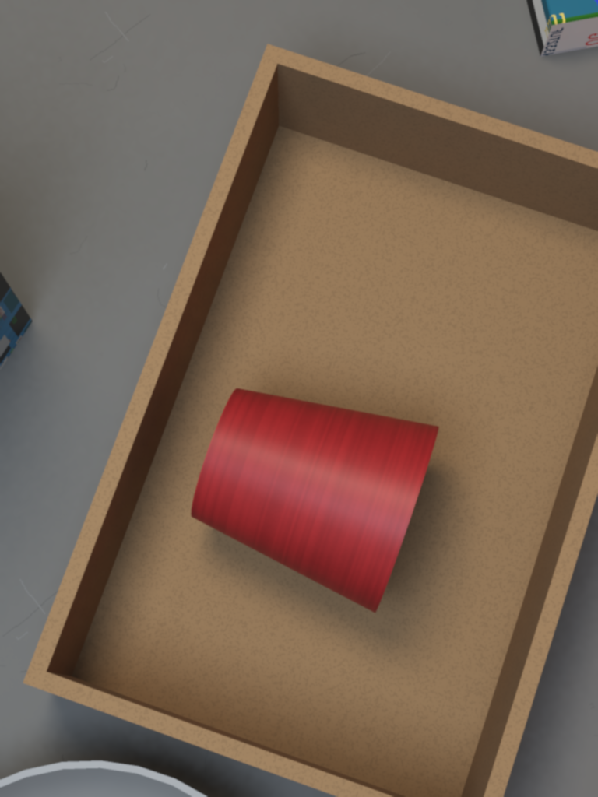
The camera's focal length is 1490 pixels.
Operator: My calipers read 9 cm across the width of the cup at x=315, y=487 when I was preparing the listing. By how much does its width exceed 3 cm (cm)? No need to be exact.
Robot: 6 cm
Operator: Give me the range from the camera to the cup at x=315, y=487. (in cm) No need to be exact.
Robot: 62 cm
